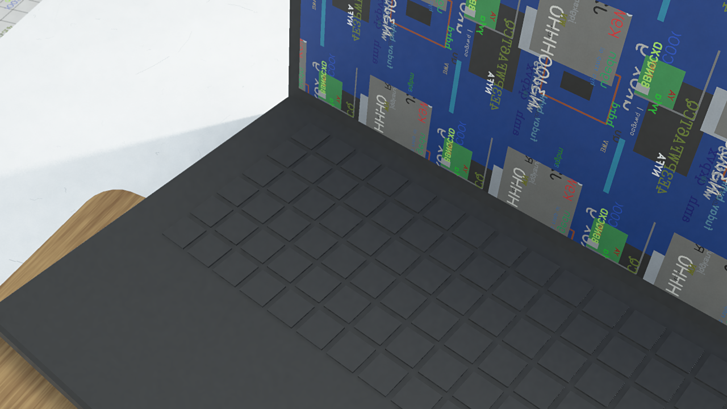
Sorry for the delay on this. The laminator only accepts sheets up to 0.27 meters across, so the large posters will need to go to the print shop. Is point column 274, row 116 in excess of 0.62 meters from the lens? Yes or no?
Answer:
no
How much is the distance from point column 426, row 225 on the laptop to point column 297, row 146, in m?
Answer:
Somewhere around 0.09 meters.
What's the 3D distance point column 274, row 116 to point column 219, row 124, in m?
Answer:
Just about 0.04 meters.
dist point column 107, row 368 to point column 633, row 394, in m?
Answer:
approx 0.23 meters
